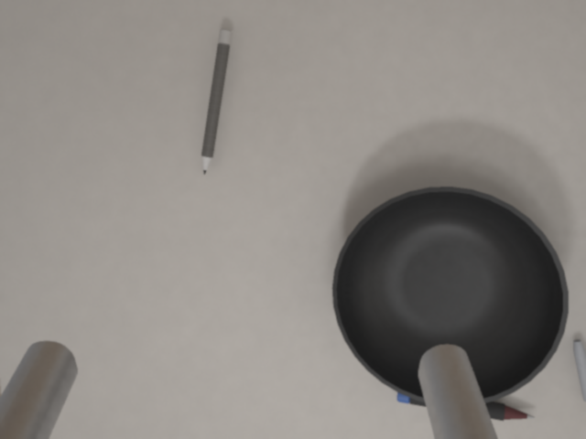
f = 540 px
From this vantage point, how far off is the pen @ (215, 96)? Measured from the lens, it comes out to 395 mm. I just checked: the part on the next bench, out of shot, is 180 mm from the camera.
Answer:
395 mm
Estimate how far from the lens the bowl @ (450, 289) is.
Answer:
370 mm
